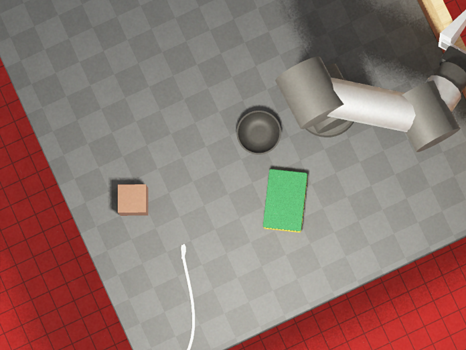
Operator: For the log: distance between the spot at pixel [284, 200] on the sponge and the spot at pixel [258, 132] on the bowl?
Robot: 0.15 m
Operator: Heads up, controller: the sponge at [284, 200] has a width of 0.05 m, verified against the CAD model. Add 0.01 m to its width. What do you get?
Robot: 0.06 m
